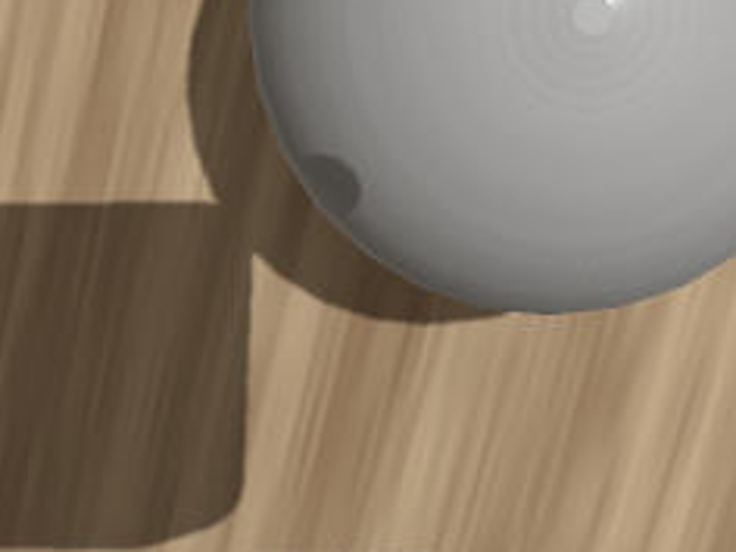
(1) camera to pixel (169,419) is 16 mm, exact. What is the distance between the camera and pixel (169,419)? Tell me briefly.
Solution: That 16 mm doesn't fit this picture. I'd estimate 16.2 cm.
